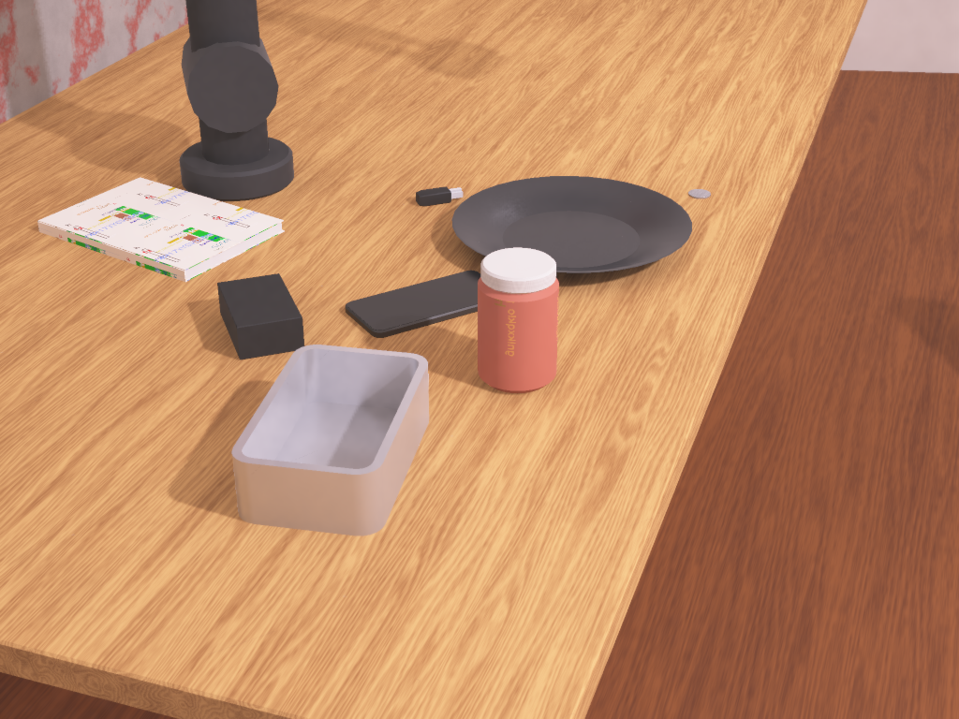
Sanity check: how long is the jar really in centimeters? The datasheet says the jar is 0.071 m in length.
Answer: 7.1 cm
